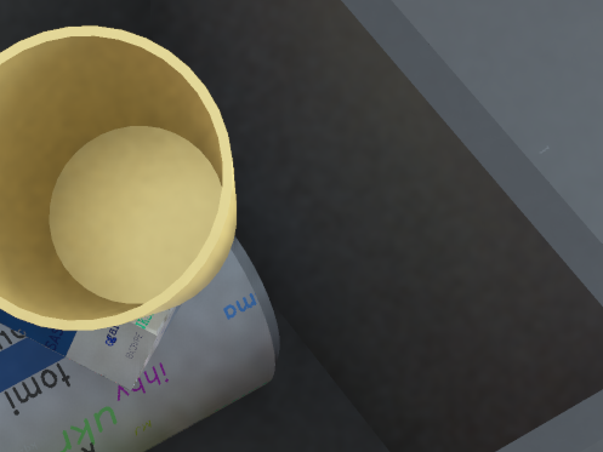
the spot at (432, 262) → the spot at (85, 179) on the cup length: 115 mm
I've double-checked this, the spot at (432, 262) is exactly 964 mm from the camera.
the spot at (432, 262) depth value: 964 mm
